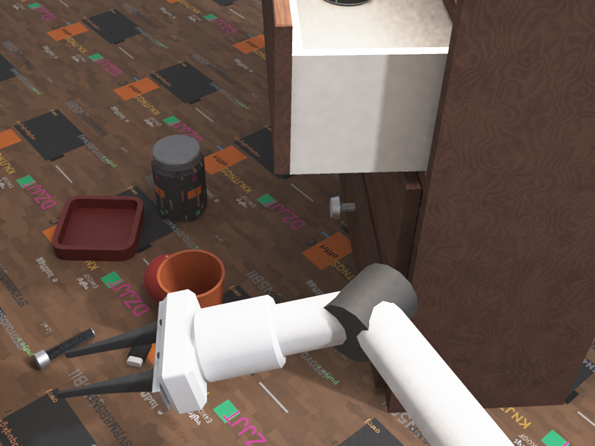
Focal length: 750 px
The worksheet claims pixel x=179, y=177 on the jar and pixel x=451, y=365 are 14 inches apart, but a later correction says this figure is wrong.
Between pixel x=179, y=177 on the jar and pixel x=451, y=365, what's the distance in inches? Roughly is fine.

Close to 16 inches.

